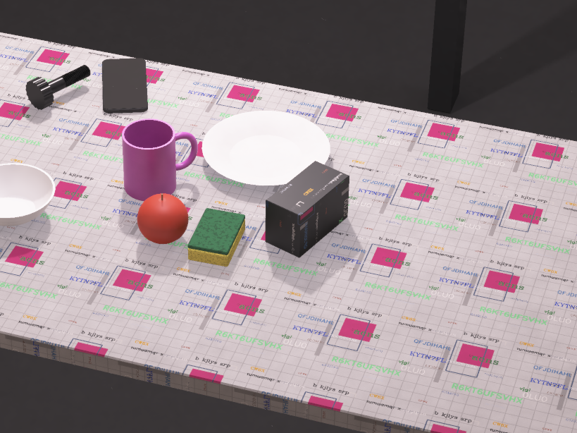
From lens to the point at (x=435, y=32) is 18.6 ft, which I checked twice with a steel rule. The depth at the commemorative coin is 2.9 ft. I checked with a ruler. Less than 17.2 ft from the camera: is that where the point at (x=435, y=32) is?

No.

